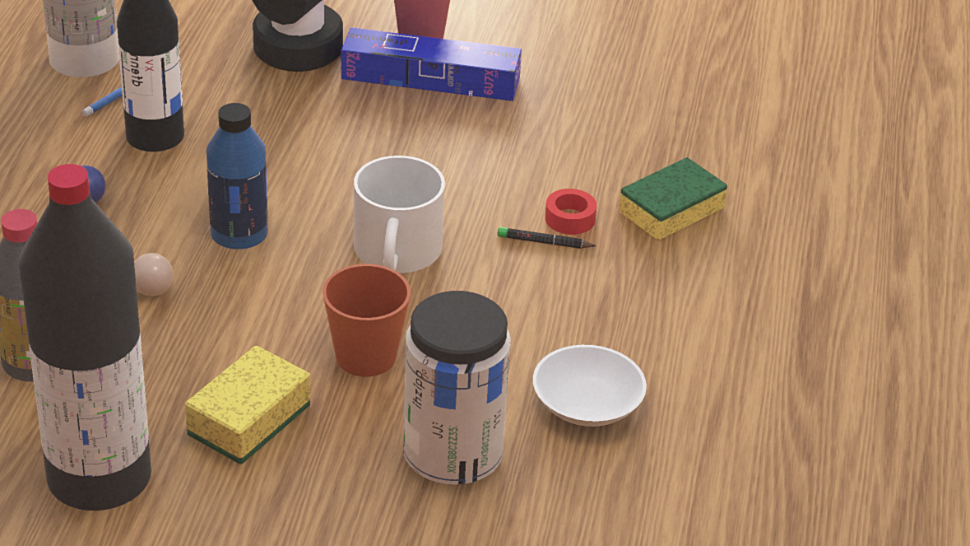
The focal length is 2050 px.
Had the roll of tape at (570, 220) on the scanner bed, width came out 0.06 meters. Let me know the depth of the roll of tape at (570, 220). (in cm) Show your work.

Real span = 6.0 cm (given)
Edge pixels: (545, 209), (596, 213)
Apparent span = √((596 - 545)² + (213 - 209)²) = 51 px
Depth = focal length × real span / apparent span = 2050 × 6.0 / 51 = 241.2 cm
